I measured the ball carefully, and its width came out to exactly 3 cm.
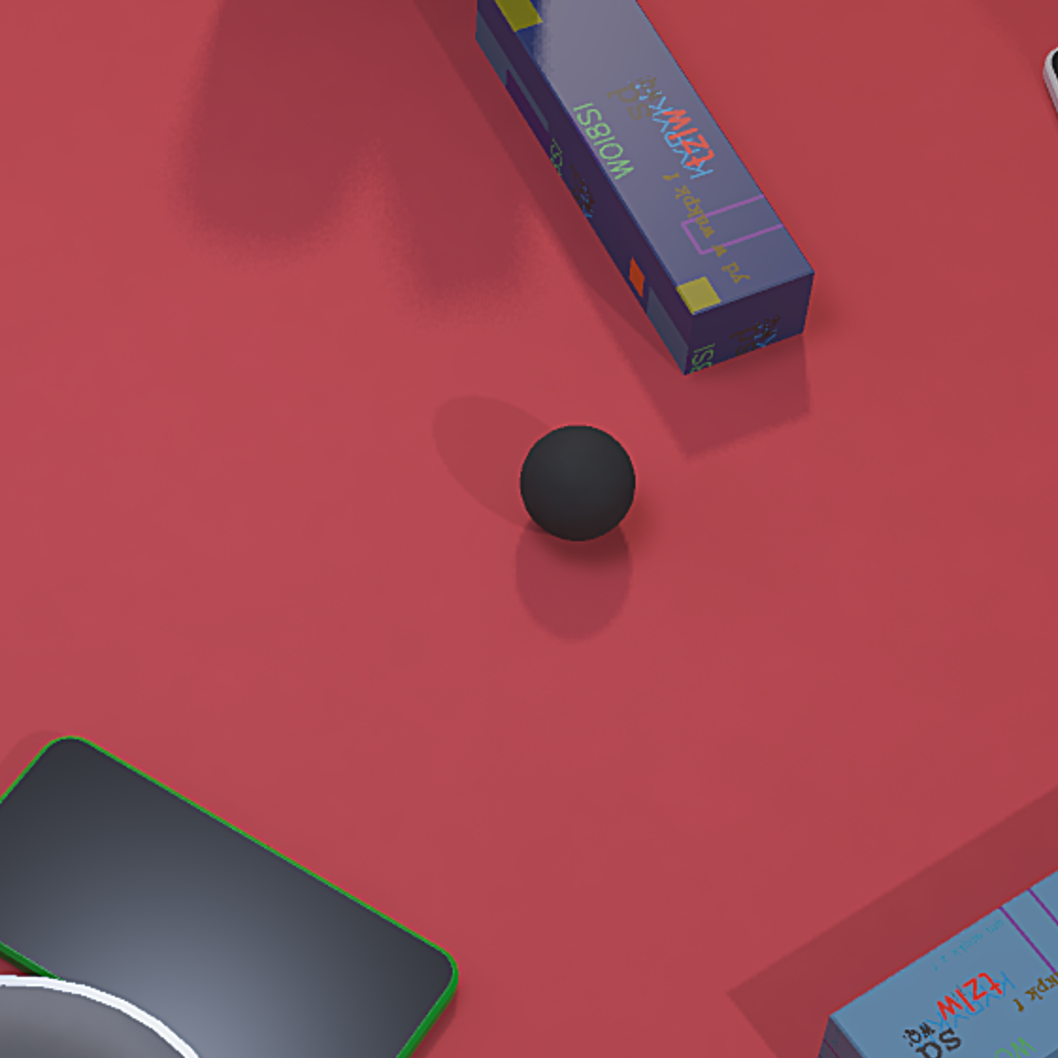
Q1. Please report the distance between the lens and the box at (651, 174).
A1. The z-distance from the camera to the box at (651, 174) is 95 cm.

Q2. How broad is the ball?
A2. In reality, the ball is 3 cm wide.

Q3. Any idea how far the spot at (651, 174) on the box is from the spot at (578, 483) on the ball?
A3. The direct distance between the spot at (651, 174) on the box and the spot at (578, 483) on the ball works out to 10.9 cm.

